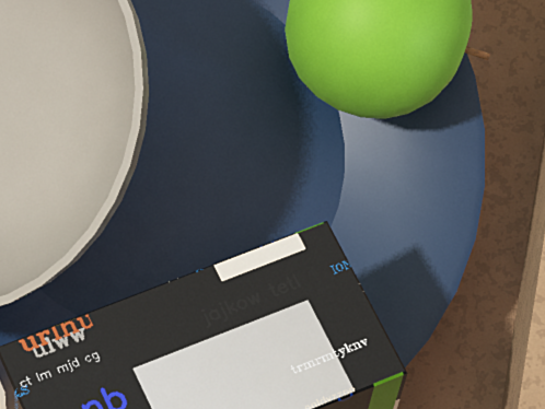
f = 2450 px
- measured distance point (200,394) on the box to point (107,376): 3.1 cm
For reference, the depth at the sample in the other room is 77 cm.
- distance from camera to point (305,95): 90.6 cm
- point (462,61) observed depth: 89.9 cm
